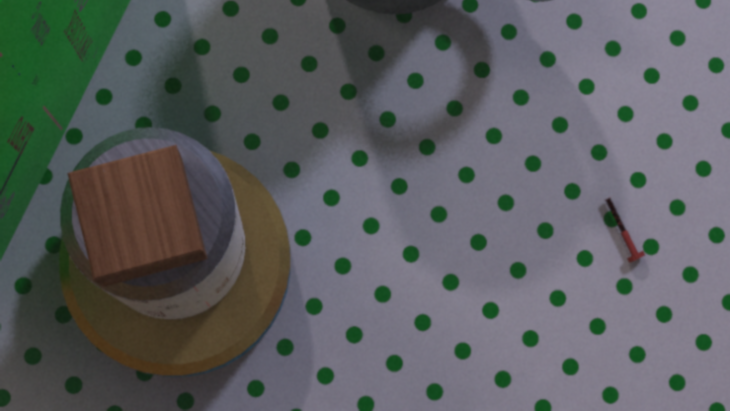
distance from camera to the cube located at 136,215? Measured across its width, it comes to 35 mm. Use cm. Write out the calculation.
Physical span ~ 3.5 cm (given)
Edges: (81, 230), (192, 202)
Apparent span = sqrt((192 - 81)**2 + (230 - 202)**2) = 114 px
Focal length ~ 1990 px
Depth = focal length * physical span / apparent span = 1990 * 3.5 / 114 = 61.1 cm
